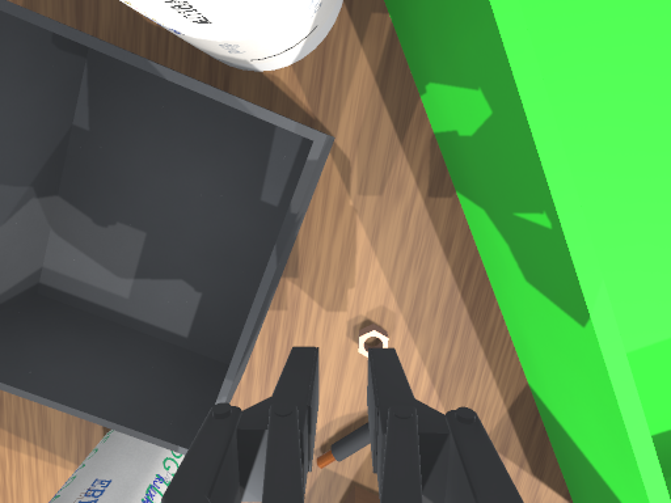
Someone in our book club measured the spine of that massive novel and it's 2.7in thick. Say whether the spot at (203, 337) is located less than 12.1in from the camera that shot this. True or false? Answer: true
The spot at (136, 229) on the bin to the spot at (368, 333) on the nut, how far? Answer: ~4.3in
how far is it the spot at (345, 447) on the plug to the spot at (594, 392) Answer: ~4.8in
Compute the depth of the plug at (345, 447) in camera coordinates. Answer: ~7.5in
